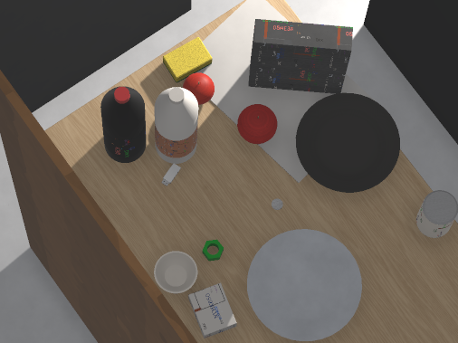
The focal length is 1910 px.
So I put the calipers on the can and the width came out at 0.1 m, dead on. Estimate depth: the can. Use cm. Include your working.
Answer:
Actual size ≈ 10.0 cm (given)
Endpoints: (421, 206), (452, 221)
Size in the image = sqrt((452 - 421)^2 + (221 - 206)^2) = 34 px
Depth = focal length * actual size / size in the image = 1910 * 10.0 / 34 = 561.8 cm
